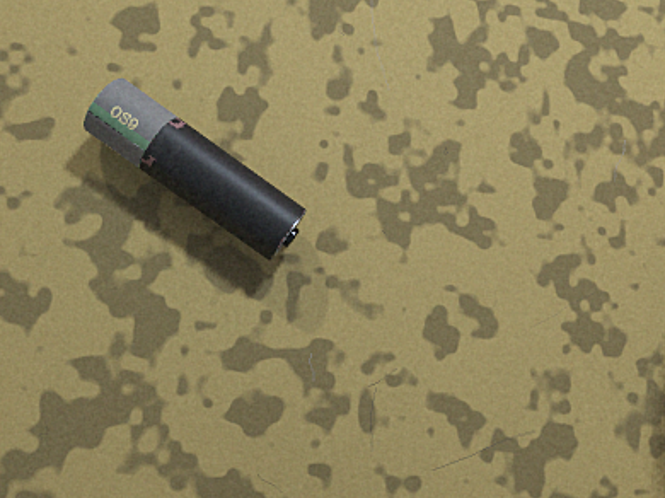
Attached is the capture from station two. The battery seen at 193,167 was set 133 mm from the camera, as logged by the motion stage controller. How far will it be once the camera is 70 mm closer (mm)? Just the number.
63
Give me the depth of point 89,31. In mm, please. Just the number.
147
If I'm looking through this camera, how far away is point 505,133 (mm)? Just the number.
157
